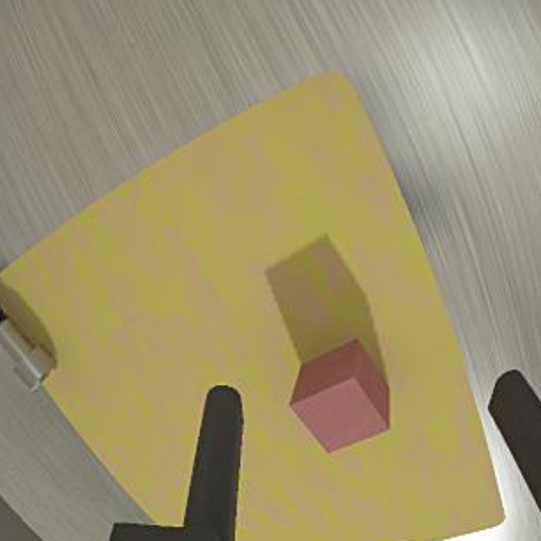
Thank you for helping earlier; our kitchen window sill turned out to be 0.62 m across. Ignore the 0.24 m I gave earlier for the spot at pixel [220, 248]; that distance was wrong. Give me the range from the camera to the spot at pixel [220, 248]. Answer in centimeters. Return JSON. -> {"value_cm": 22.9}
